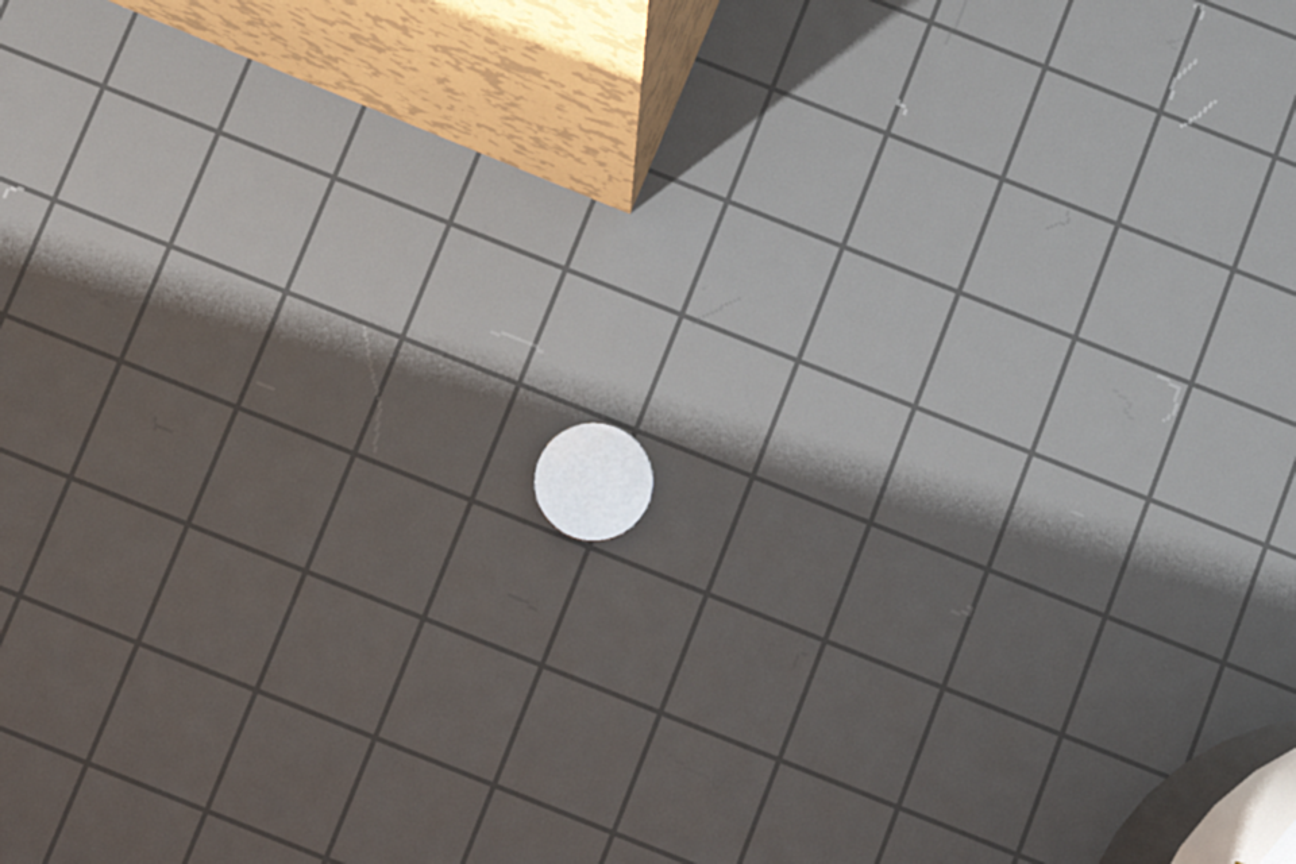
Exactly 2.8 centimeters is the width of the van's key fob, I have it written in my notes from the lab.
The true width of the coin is 1.9 centimeters.
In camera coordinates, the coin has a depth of 36.7 centimeters.
